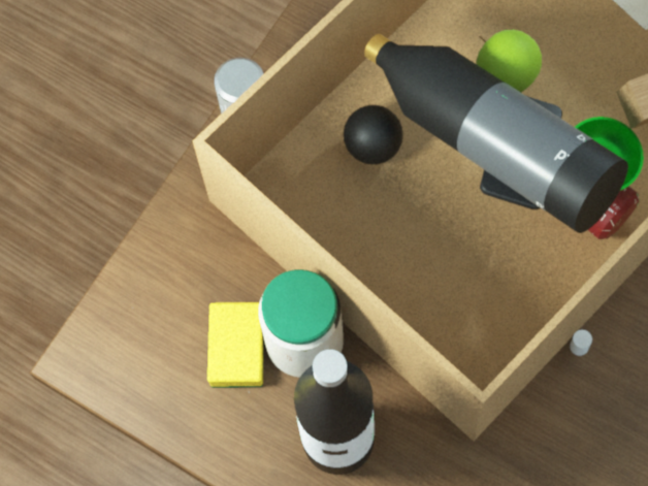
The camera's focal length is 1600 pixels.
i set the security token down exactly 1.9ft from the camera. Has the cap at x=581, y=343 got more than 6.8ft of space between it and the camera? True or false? false
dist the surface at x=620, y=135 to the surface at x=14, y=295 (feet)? A string stretched from the surface at x=620, y=135 to the surface at x=14, y=295 would measure 3.7ft.
